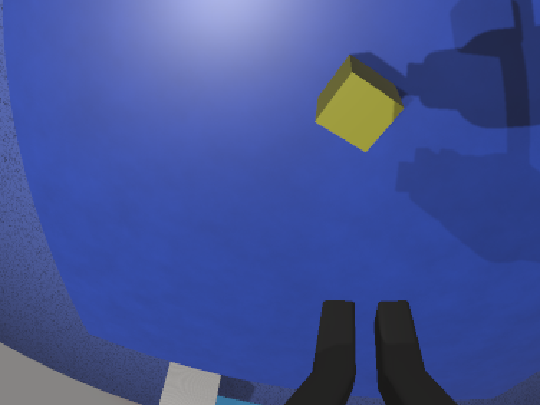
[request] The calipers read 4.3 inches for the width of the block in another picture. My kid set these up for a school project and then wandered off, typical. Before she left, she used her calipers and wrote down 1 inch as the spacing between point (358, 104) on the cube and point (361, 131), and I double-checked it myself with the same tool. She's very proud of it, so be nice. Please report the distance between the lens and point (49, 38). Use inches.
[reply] 12.3
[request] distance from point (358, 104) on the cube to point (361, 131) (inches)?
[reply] 1
